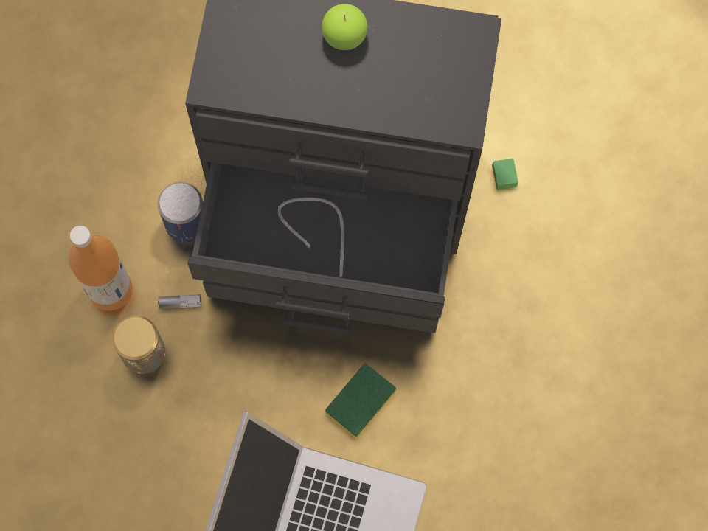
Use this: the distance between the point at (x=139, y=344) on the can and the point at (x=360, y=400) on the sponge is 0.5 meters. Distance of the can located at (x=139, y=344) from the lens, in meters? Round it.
3.2 meters
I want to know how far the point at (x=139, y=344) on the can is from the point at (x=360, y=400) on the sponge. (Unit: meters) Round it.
0.5 meters
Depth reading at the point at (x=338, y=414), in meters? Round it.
3.3 meters
